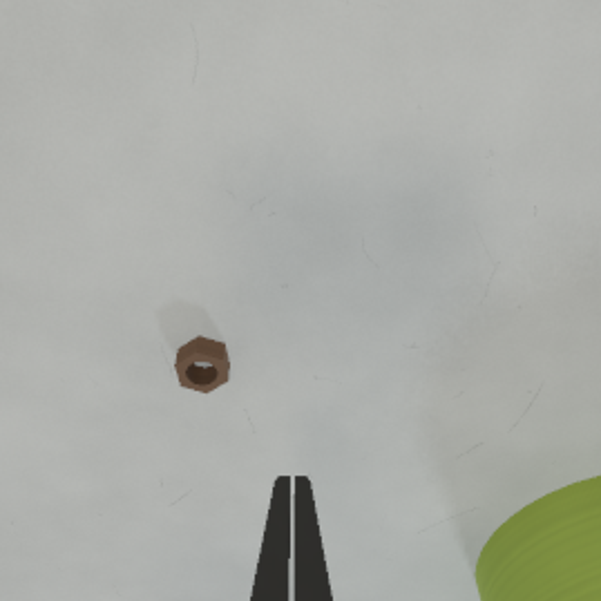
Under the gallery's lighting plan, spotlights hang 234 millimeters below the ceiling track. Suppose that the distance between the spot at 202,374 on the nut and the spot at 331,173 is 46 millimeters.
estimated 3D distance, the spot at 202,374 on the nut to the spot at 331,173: 46 millimeters
